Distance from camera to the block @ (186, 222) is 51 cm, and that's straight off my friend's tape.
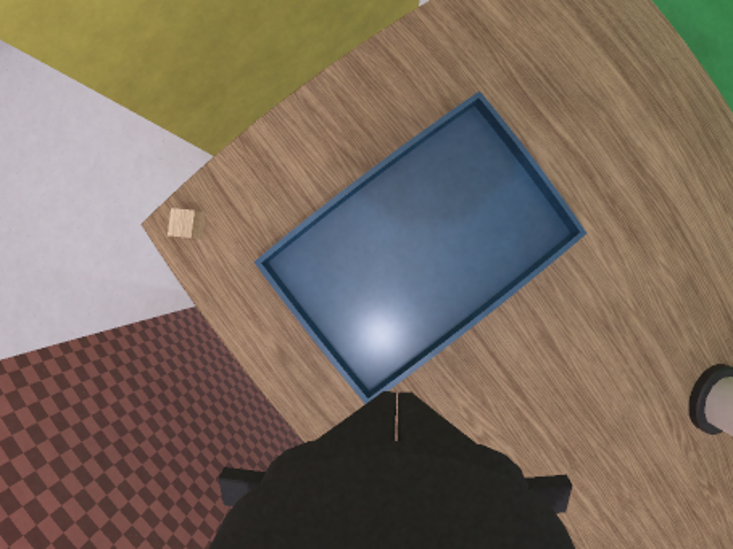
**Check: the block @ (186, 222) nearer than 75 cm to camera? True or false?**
True

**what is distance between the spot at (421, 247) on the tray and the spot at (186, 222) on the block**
28 cm

